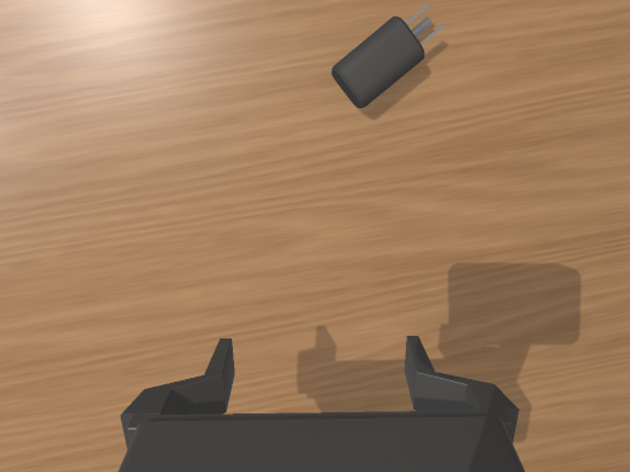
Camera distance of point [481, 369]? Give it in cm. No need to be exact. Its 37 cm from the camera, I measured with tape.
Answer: 37
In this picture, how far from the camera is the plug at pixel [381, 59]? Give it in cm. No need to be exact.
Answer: 29
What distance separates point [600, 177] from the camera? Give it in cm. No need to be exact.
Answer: 35
